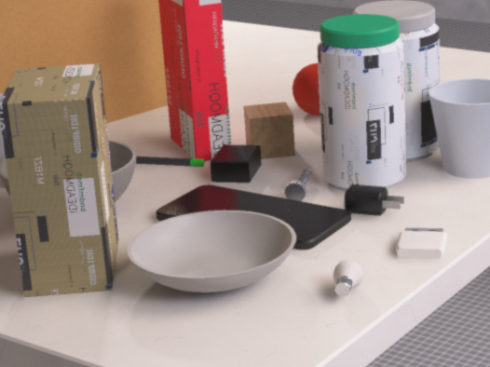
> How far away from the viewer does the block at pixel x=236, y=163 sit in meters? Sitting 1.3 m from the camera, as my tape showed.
1.3 m
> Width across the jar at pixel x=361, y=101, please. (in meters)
around 0.083 m
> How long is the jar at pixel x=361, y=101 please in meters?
around 0.169 m
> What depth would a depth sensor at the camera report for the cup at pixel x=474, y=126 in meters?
around 1.264 m
